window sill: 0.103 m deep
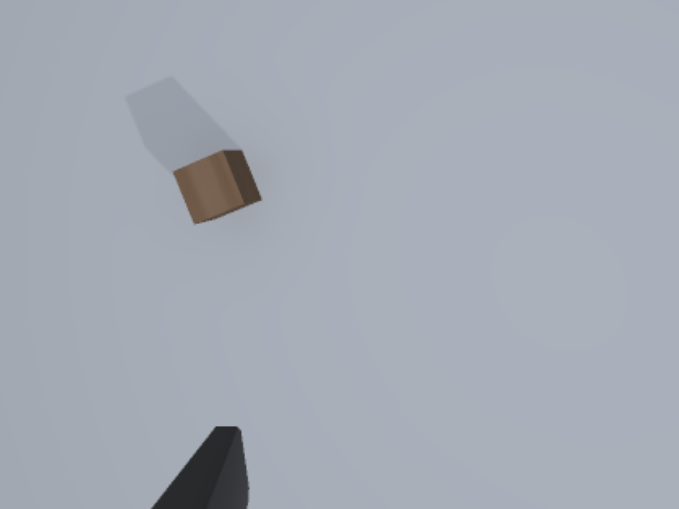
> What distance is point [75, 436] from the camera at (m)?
0.355 m
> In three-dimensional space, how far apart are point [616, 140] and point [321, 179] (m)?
0.113 m
